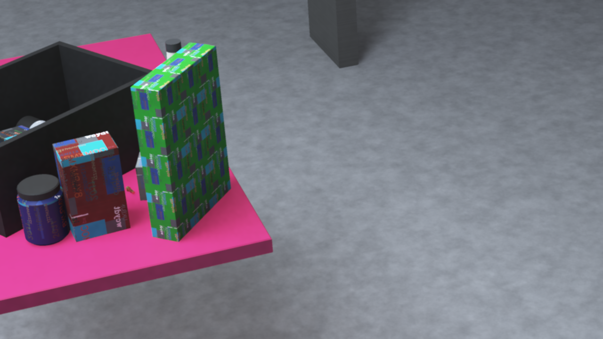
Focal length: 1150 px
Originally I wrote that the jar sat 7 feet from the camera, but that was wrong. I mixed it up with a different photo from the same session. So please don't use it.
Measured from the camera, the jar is 6 feet away.
